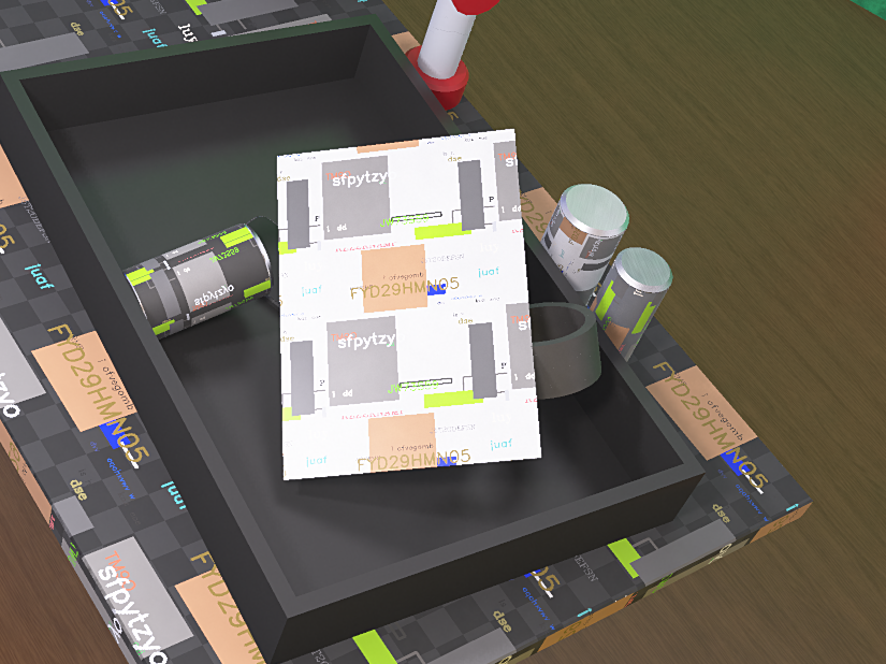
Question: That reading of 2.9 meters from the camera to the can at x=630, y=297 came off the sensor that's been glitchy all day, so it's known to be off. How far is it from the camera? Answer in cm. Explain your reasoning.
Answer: True size ≈ 8.4 cm
Edges: (607, 334), (654, 252)
Size in pixels = √((654 − 607)² + (334 − 252)²) = 95 px
Focal length ≈ 1610 px
Depth = focal length × true size ÷ size in pixels = 1610 × 8.4 ÷ 95 = 142.4 cm
